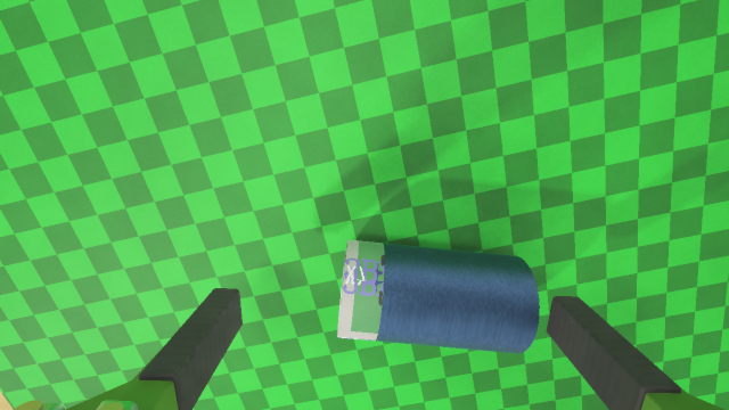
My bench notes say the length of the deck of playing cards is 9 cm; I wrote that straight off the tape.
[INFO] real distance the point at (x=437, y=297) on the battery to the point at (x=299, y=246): 6 cm.
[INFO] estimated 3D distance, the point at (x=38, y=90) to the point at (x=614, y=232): 21 cm.
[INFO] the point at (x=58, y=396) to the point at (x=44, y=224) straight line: 9 cm.
